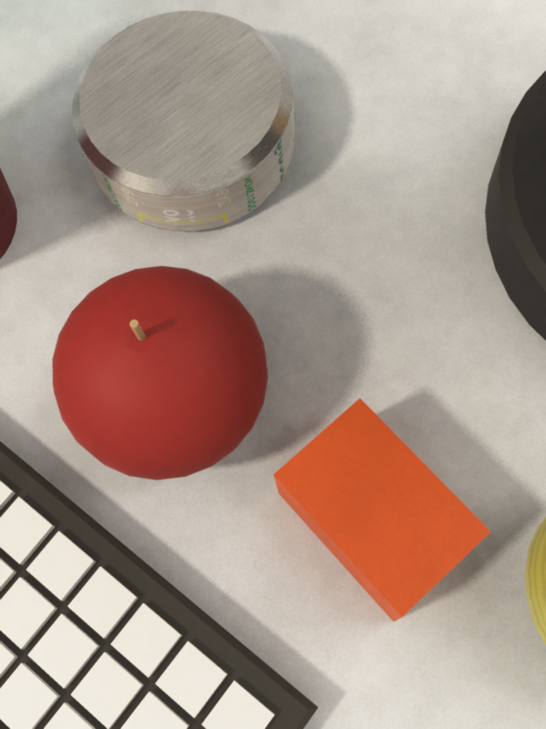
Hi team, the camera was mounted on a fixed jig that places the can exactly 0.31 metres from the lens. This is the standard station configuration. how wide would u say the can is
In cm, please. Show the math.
Depth ≈ 31.0 cm (from the question)
Endpoints: (90, 166), (288, 72)
Size in pixels = √((288 - 90)² + (166 - 72)²) = 219 px
Focal length ≈ 820 px
True size = depth · size in pixels / focal length = 31.0 · 219 / 820 = 8.3 cm
